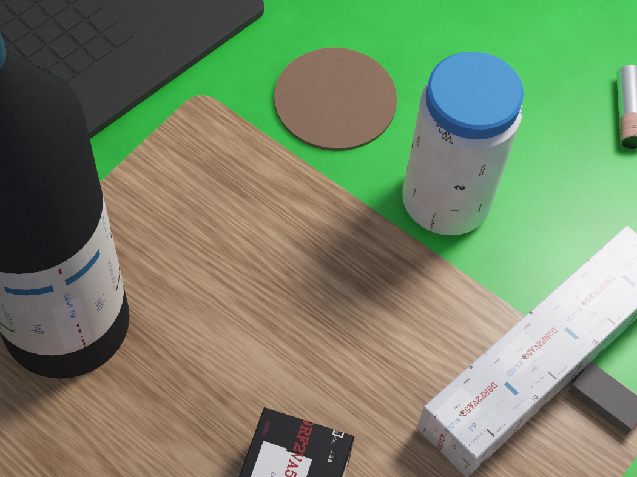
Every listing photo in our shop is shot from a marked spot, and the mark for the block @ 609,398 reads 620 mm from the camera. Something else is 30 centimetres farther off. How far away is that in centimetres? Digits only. 92
